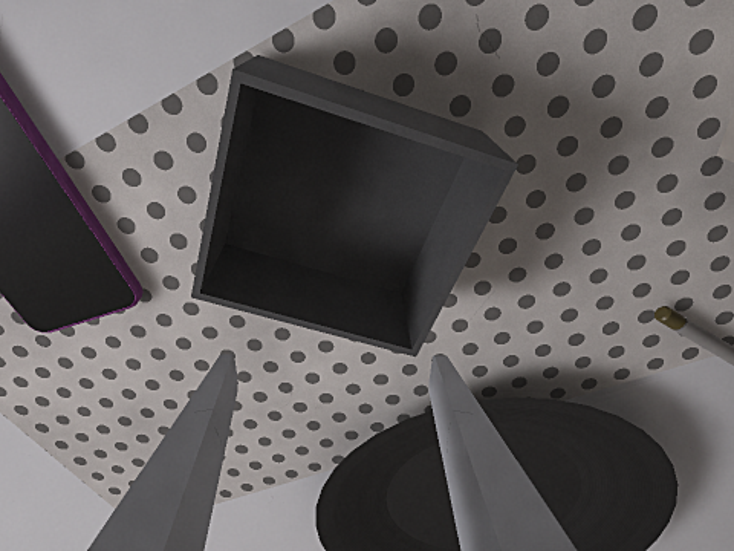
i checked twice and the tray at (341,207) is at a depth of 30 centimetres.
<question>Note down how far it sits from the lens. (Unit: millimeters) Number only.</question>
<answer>300</answer>
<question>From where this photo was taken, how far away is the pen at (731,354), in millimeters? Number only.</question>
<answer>366</answer>
